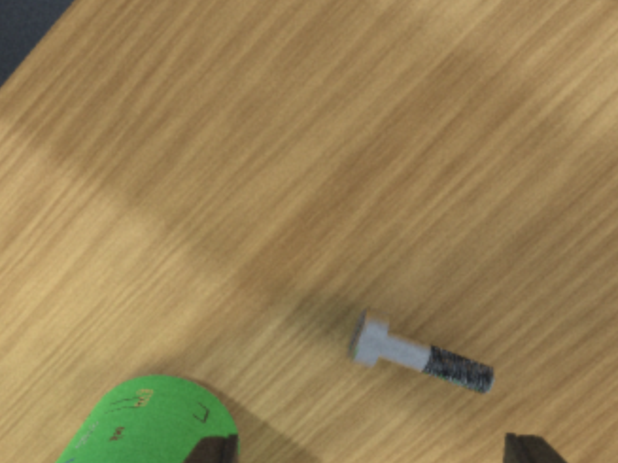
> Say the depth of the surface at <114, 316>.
about 22.4 centimeters
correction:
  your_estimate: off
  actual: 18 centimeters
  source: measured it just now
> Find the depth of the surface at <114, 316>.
18 centimeters
